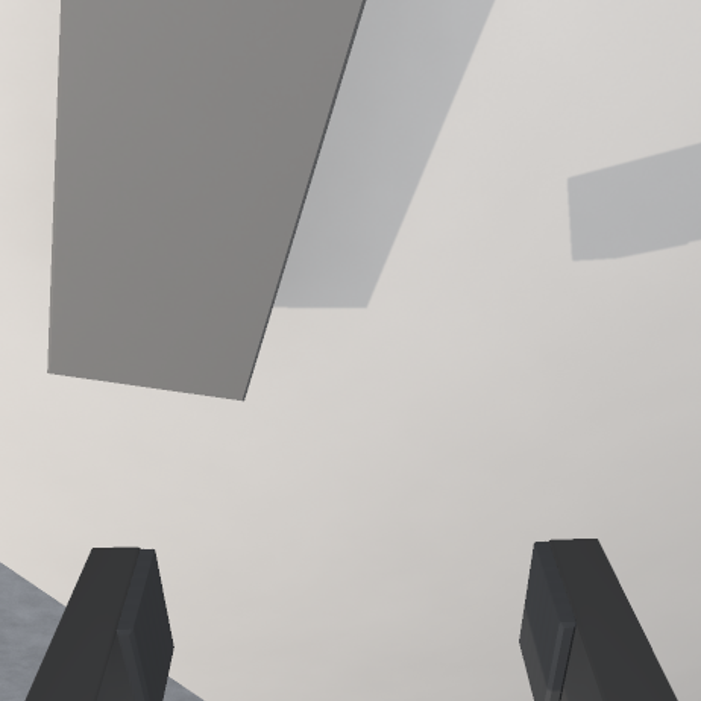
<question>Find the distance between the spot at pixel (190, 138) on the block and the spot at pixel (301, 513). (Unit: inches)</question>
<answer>6.8</answer>
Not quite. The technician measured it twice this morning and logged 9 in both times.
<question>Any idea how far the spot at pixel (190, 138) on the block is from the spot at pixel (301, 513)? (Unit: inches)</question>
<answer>9</answer>
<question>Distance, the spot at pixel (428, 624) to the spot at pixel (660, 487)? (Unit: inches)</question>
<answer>6.5</answer>
